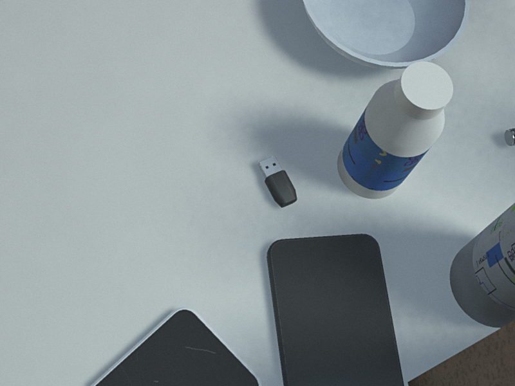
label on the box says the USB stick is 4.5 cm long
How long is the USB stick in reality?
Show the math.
Actual size = 4.5 cm (your figure)
There's nothing to calculate: the length is 4.5 cm.
